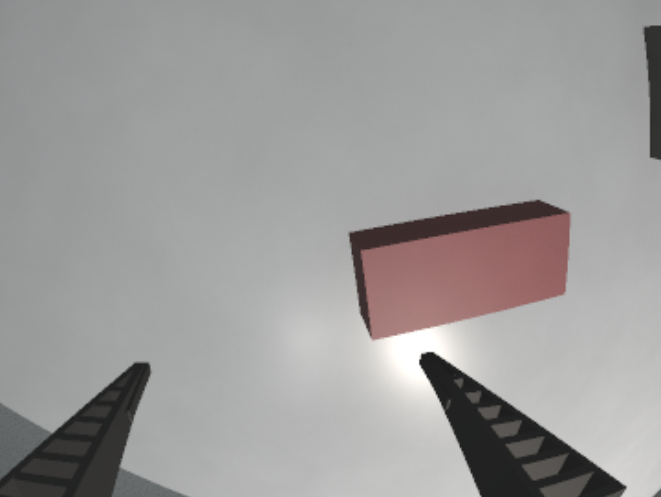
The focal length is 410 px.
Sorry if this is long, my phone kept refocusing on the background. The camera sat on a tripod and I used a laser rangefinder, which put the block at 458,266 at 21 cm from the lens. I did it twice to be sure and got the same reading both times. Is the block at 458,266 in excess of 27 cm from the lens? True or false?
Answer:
False.
